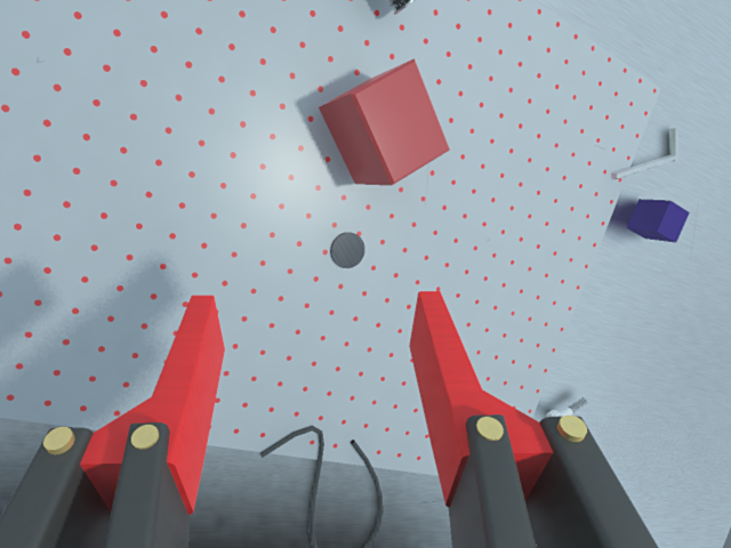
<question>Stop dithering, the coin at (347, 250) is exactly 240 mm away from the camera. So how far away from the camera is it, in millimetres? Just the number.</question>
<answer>240</answer>
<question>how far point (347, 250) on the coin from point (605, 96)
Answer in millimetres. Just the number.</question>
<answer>188</answer>
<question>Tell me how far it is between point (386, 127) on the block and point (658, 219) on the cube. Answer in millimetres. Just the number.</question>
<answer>210</answer>
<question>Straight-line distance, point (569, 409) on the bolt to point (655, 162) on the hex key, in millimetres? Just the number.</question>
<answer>170</answer>
